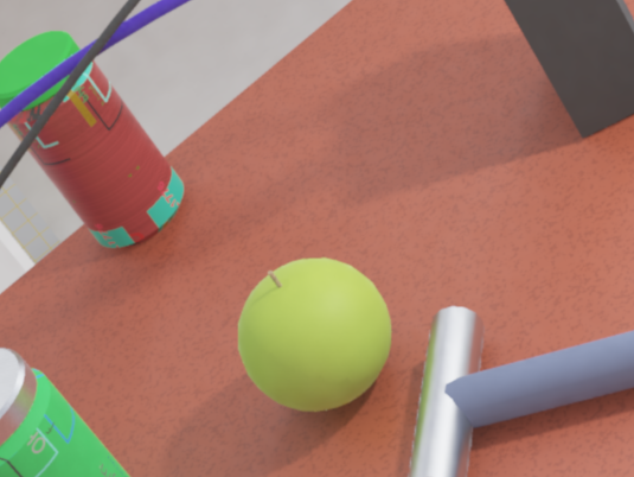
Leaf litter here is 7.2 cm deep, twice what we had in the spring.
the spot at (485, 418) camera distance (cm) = 93.6
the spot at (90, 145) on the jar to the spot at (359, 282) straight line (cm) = 25.3
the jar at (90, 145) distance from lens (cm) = 117.7
